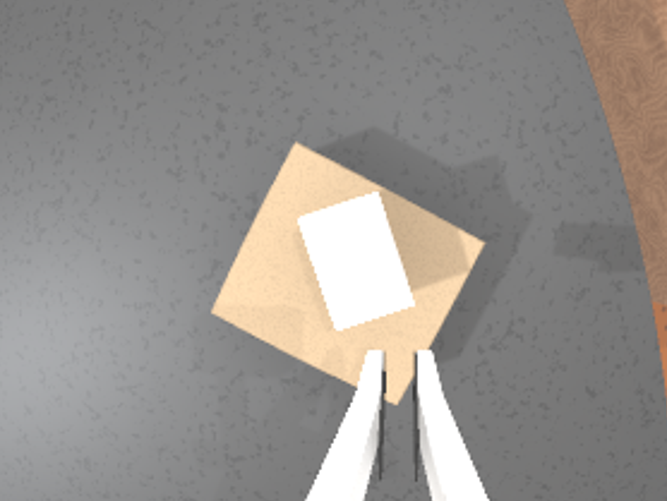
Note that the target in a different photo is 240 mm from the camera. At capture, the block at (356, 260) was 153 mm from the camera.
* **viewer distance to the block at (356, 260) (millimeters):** 153
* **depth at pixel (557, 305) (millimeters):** 210
